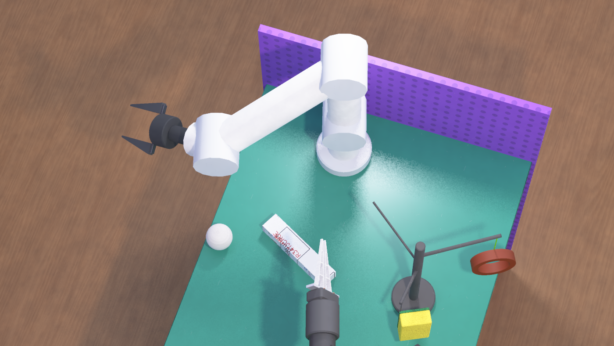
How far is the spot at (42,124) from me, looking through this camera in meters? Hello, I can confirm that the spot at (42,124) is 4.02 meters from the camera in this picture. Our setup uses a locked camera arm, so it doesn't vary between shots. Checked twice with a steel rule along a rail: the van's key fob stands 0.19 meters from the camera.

You said it's 4.02 meters.

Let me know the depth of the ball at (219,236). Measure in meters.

The depth is 3.11 meters.

